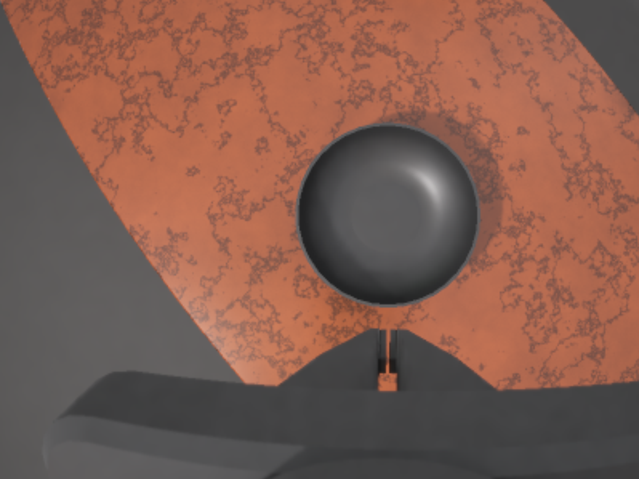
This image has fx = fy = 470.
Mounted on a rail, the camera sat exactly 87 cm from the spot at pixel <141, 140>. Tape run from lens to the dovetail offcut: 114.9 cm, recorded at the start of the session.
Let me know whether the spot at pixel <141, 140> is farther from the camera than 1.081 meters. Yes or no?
No.
